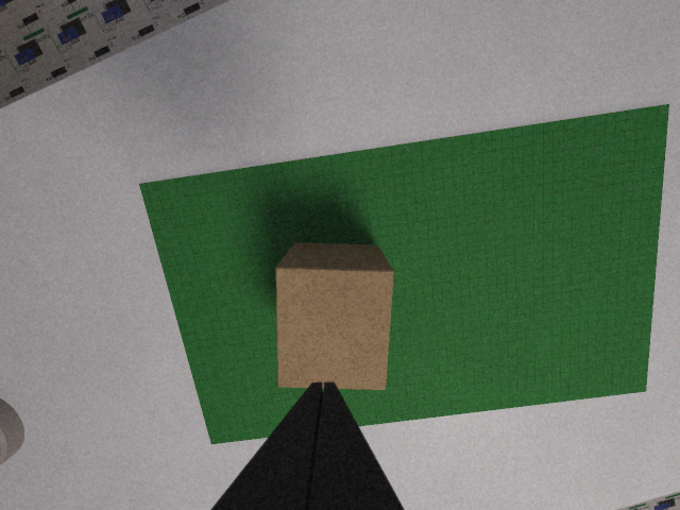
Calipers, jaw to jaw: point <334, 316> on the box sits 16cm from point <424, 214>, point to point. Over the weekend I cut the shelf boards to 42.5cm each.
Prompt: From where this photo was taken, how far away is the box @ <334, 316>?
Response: 24.7cm.

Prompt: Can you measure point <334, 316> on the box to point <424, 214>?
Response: 16cm.

